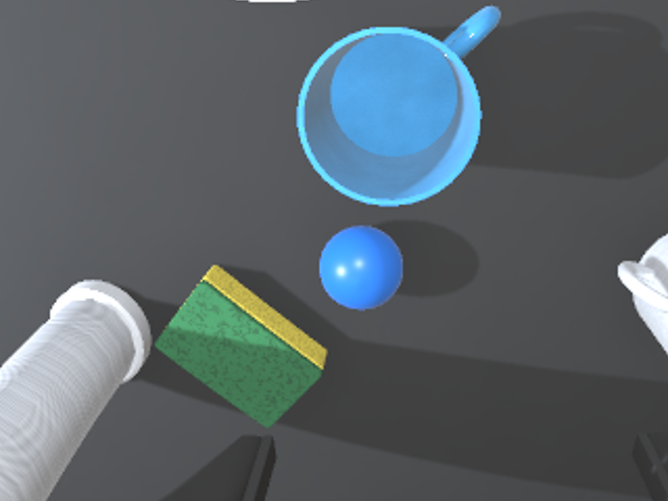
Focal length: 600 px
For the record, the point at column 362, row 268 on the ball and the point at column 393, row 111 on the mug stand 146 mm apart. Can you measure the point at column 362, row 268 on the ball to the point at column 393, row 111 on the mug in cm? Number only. 14.6
